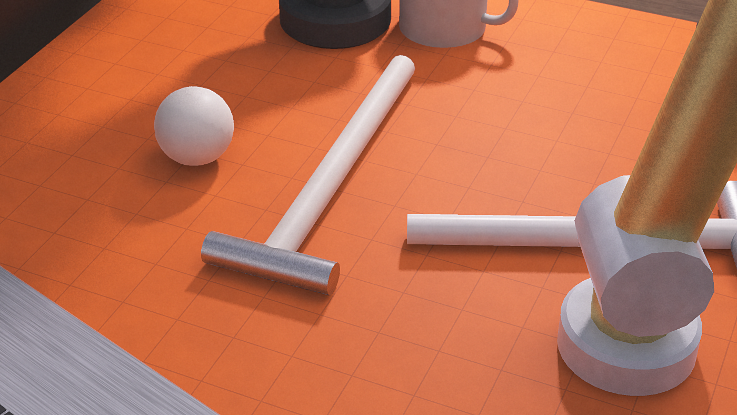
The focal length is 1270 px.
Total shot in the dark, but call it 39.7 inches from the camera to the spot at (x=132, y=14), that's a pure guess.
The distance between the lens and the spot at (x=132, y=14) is 53.4 inches.
